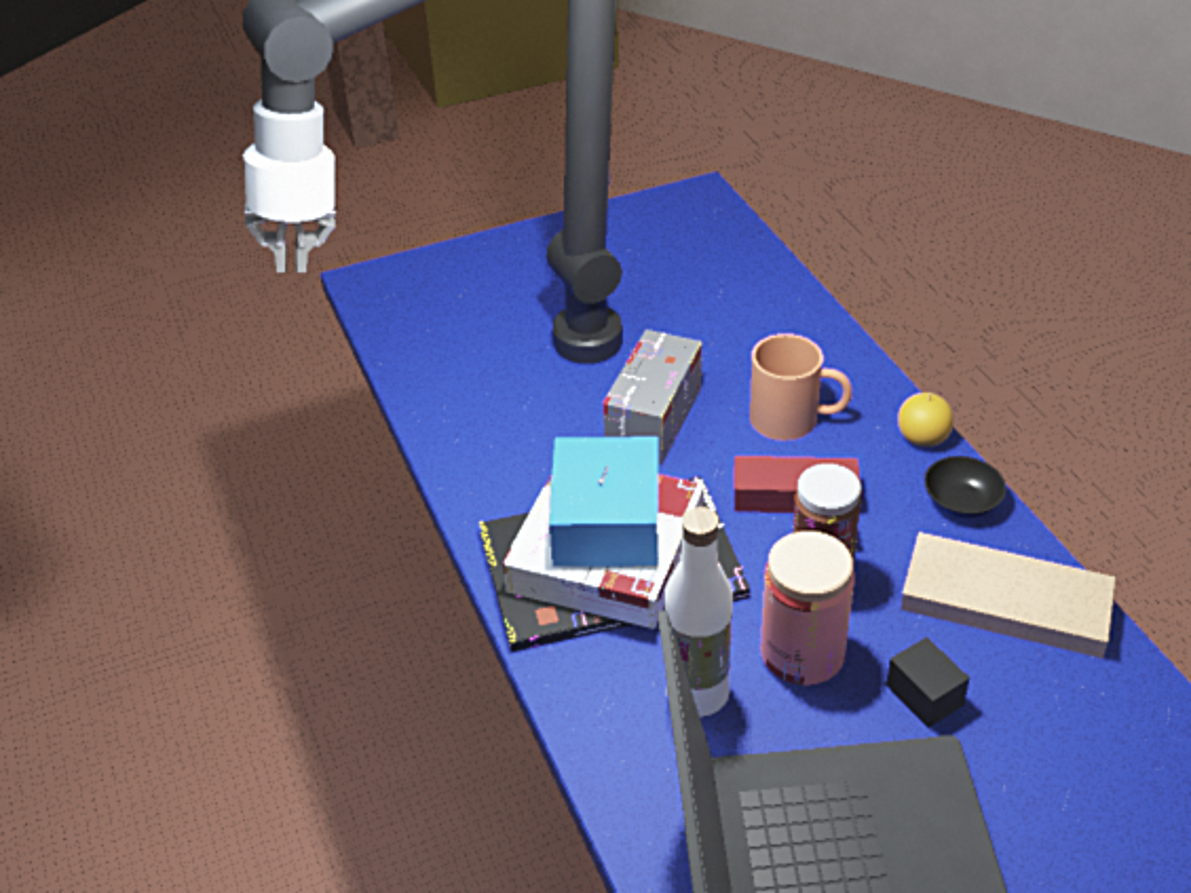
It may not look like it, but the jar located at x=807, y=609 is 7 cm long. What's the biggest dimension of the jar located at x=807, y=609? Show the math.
Actual size ≈ 7.0 cm (your figure)
No estimate is needed, so the answer is 7.0 cm.
